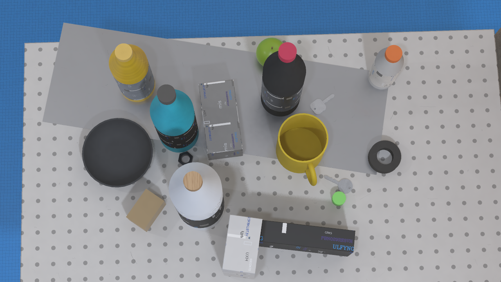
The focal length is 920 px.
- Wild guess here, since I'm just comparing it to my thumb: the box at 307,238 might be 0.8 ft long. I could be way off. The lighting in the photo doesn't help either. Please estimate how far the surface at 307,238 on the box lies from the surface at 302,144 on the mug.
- 0.7 ft or so.
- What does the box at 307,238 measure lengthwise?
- Around 0.5 ft, longest side.
